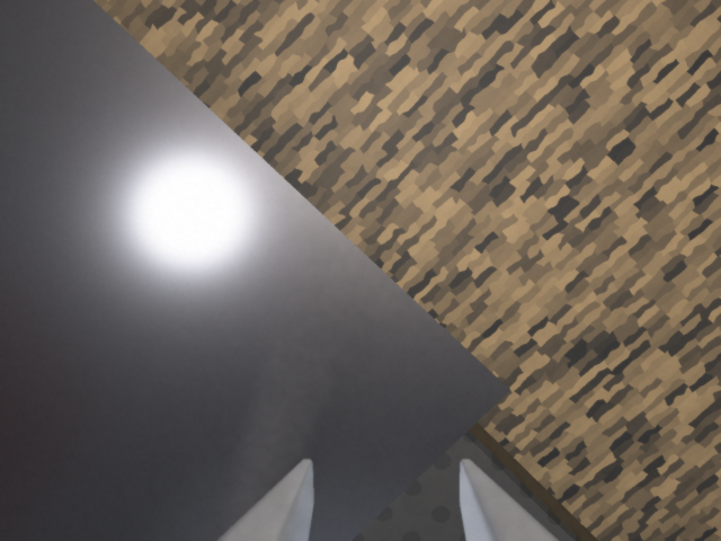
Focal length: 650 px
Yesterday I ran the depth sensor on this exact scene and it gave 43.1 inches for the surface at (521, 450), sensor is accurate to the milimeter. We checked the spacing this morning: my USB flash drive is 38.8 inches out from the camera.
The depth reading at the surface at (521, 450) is 43.1 inches.
